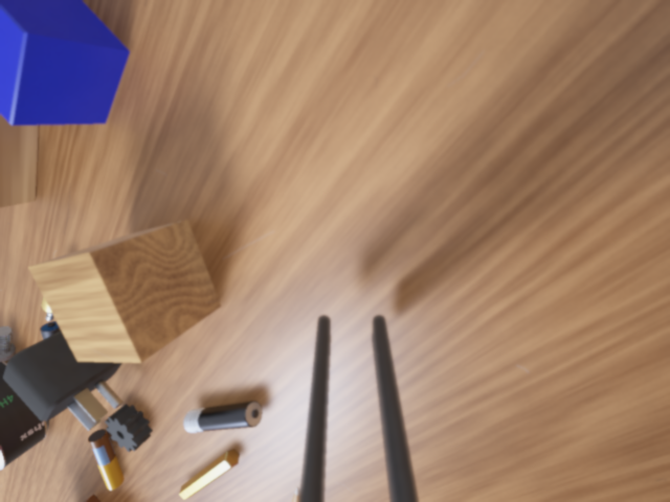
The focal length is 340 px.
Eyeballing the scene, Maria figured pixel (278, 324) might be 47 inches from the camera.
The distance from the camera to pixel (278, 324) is 5 inches.
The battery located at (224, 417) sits 6 inches from the camera.
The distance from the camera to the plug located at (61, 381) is 6 inches.
